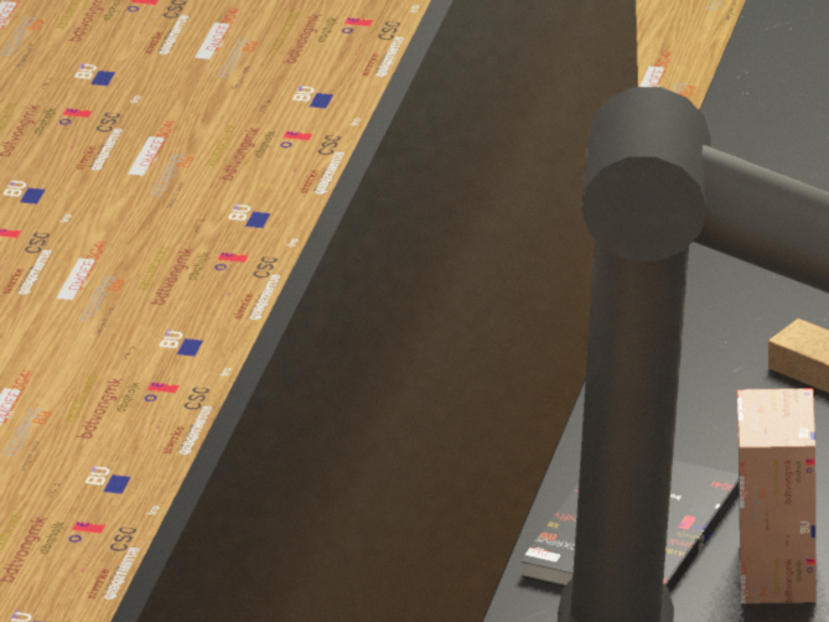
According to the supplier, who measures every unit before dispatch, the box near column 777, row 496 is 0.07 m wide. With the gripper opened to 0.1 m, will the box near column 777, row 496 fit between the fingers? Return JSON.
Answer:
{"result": true}
